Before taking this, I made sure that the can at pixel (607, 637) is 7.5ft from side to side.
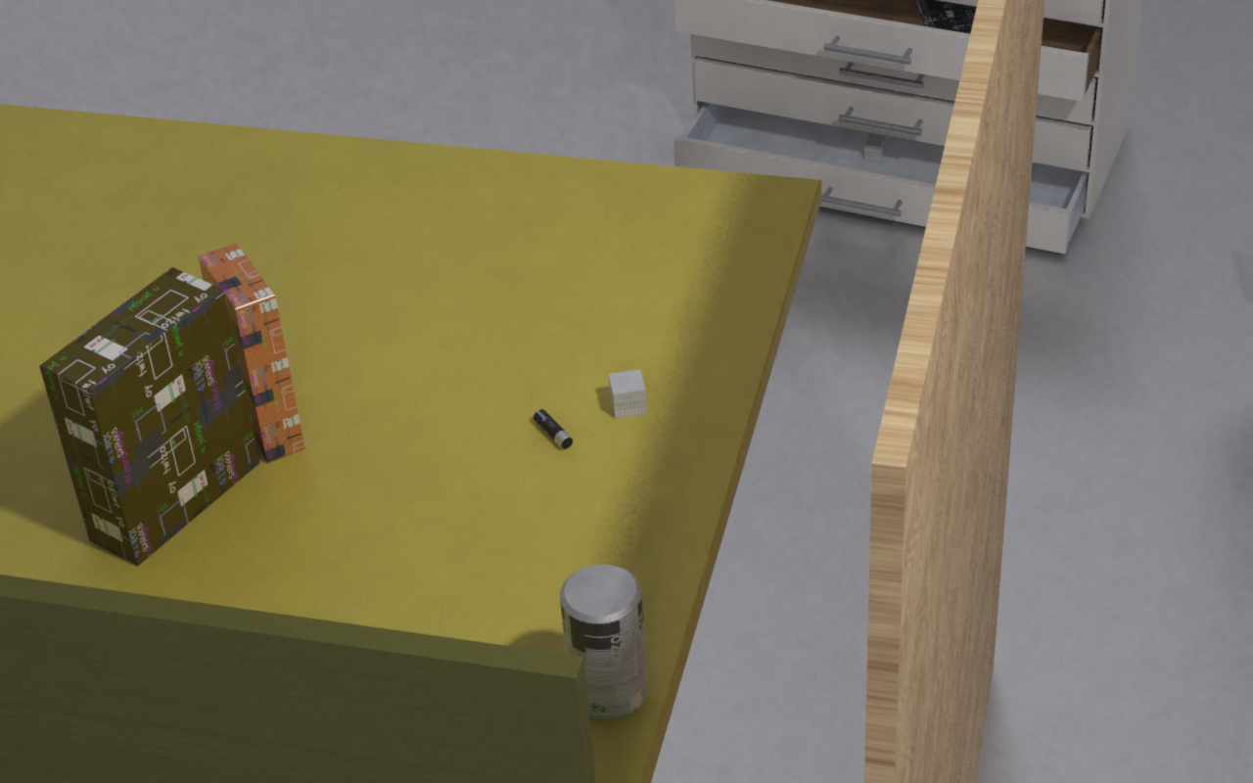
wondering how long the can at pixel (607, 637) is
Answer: About 0.4ft, I think.
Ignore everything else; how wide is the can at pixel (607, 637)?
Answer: I think there's been a mix-up: it looks like 0.2ft, not 7.5ft.
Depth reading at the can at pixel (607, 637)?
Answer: Roughly 5.9ft from the viewpoint.
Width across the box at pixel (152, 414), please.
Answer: About 0.6ft.
